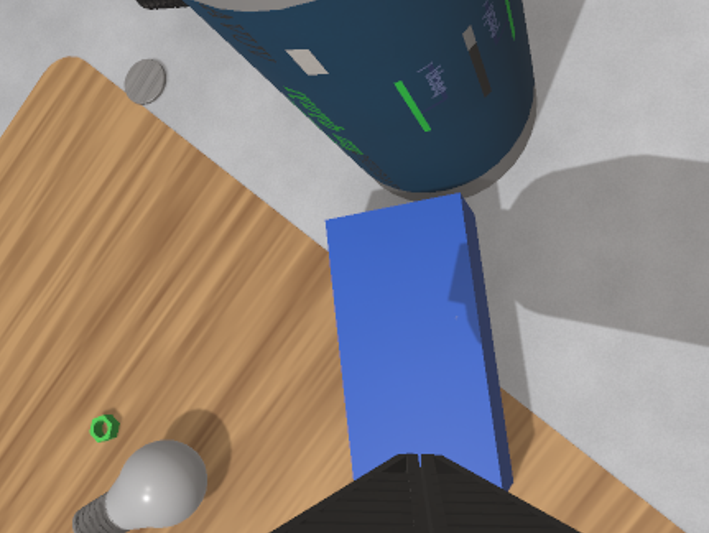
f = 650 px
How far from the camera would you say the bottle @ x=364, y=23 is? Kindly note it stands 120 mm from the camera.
That's 120 mm.
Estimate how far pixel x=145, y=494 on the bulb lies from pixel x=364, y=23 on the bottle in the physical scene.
It comes to 174 mm.
